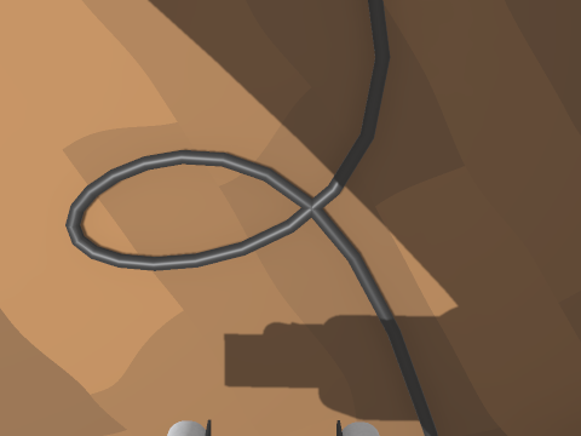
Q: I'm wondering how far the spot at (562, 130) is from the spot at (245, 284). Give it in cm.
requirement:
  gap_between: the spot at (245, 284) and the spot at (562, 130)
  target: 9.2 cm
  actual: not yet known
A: 12.4 cm.
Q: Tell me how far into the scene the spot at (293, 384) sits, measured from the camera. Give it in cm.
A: 24.7 cm.
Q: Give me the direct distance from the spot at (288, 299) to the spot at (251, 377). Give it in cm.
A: 3.4 cm.
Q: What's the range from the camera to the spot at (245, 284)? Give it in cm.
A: 23.8 cm.
